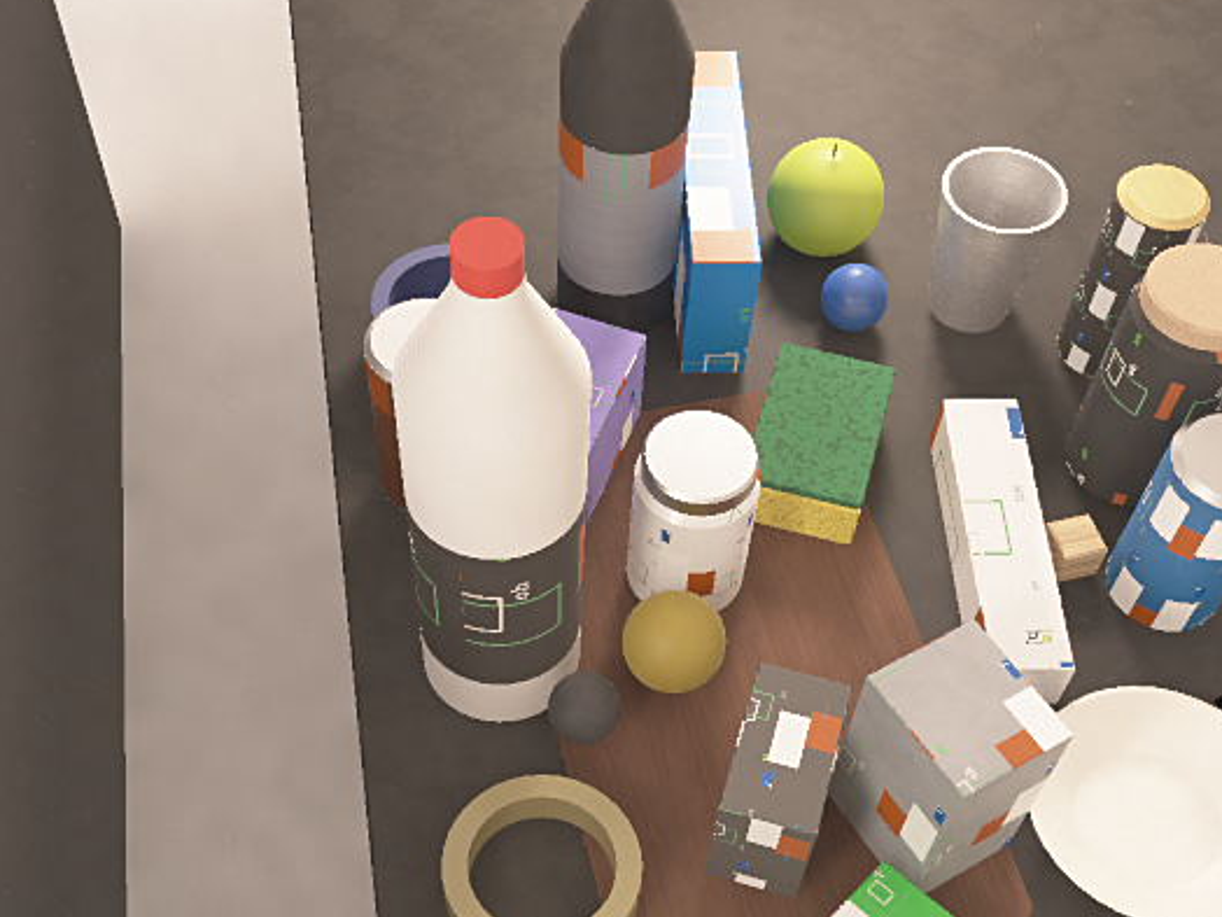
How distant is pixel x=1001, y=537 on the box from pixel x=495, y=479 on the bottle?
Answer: It's about 34.9 centimetres.
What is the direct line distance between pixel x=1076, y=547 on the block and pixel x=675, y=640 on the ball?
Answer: Straight line: 25.2 centimetres.
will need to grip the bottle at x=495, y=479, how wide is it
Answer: Roughly 8.3 centimetres.
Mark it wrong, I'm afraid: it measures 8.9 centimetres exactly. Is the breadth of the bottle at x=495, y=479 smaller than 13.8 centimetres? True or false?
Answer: true
